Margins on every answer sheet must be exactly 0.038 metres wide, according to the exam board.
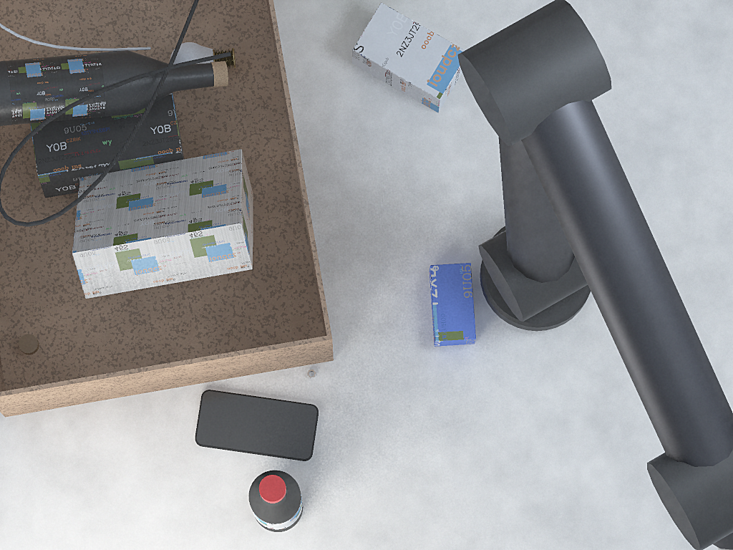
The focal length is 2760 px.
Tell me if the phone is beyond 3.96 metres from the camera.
No.
